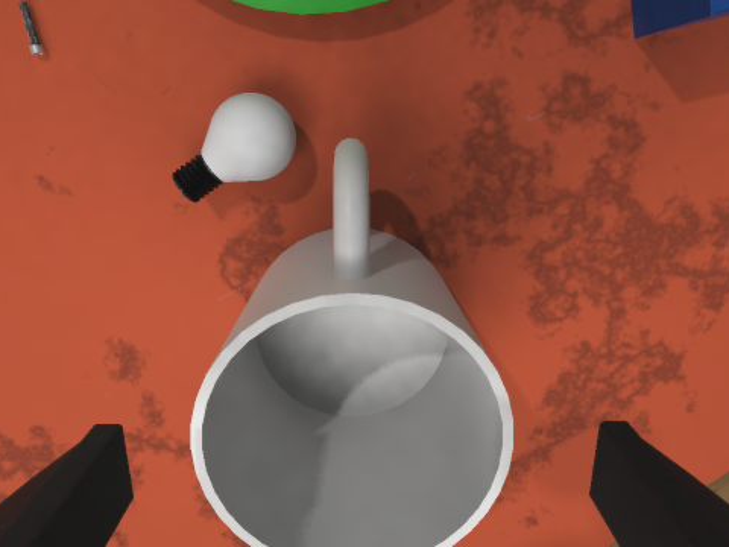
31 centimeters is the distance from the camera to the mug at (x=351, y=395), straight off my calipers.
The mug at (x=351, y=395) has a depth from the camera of 31 centimeters.
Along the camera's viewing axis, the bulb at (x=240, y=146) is 23.6 centimeters out.
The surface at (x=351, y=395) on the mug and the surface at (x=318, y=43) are 19.2 centimeters apart.
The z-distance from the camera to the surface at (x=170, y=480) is 32.9 centimeters.
